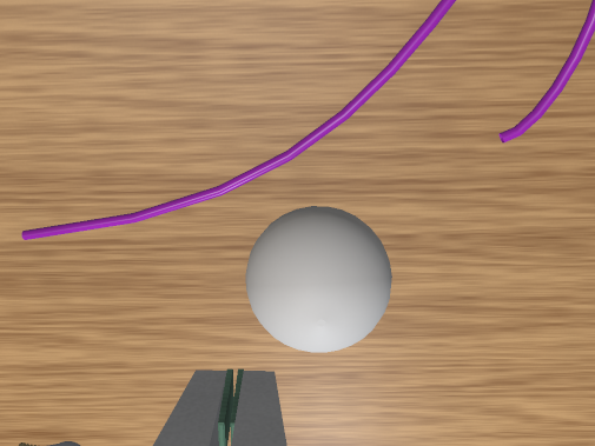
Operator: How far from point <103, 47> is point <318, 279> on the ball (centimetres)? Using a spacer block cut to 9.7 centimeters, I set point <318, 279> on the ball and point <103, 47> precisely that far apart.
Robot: Straight line: 9.7cm.
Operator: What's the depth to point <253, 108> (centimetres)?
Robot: The camera is 15.7cm from point <253, 108>.
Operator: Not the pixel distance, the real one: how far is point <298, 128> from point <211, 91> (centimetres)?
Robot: Straight line: 3cm.
